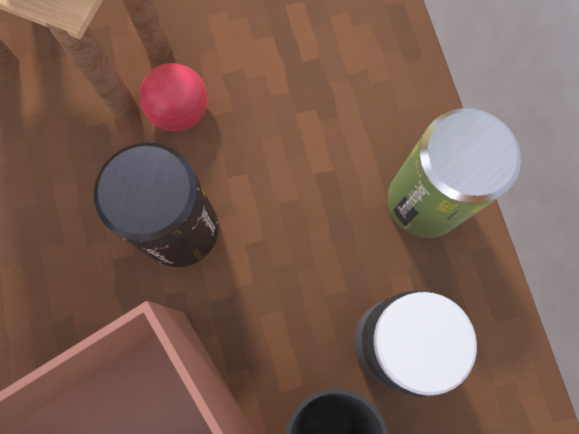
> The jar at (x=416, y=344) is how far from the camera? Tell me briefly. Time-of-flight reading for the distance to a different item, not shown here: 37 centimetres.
The jar at (x=416, y=344) has a depth from the camera of 33.4 centimetres.
